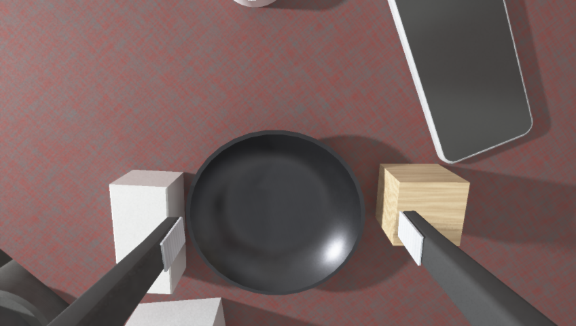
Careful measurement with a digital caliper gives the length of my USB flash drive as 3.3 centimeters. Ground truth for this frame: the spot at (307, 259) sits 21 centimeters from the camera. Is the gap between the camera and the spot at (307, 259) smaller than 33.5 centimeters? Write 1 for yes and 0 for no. 1
